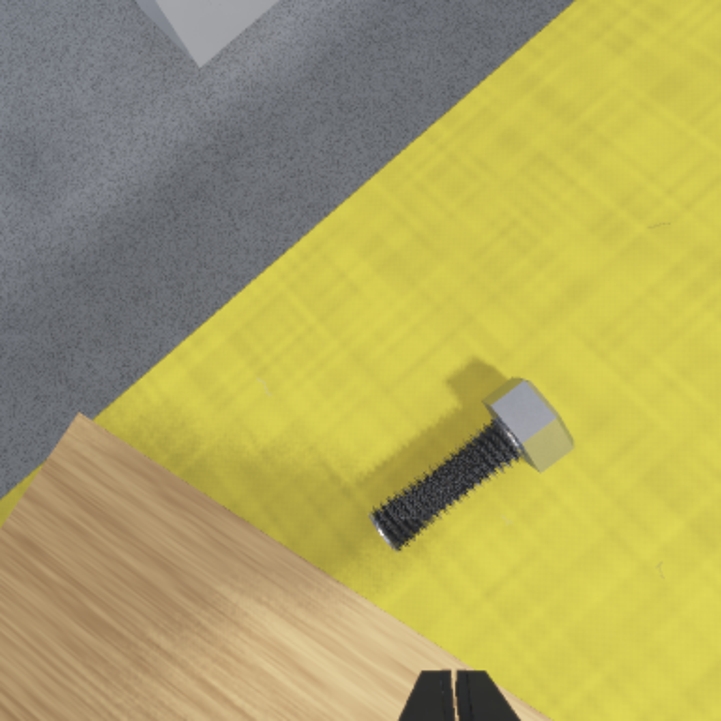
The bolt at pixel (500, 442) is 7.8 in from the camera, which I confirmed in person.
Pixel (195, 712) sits 8.2 in from the camera.
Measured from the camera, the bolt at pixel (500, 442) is 7.8 in away.
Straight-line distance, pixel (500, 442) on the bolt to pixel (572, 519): 1.1 in.
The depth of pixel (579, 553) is 7.8 in.
